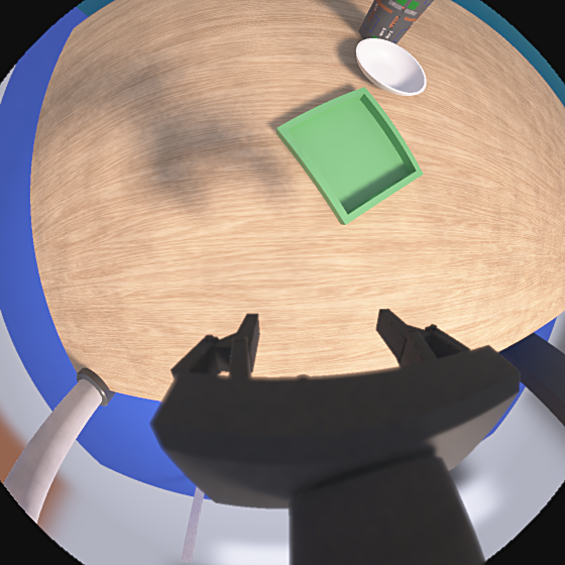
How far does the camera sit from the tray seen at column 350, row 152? 0.187 metres.
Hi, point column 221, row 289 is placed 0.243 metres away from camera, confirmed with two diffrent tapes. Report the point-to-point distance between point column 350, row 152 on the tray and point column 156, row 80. 0.273 metres.
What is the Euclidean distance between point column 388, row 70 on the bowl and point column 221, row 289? 0.364 metres.
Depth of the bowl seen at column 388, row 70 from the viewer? 0.155 metres.
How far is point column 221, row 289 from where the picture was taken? 0.243 metres.
